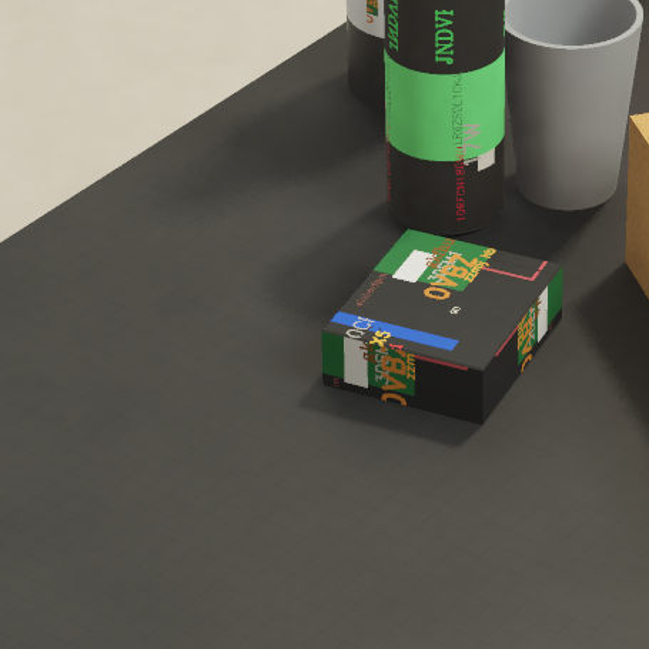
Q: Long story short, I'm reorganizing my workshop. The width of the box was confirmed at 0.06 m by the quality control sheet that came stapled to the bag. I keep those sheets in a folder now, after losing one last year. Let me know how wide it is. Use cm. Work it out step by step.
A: Actual size = 6.0 cm (given)
No estimate is needed, so the answer is 6.0 cm.
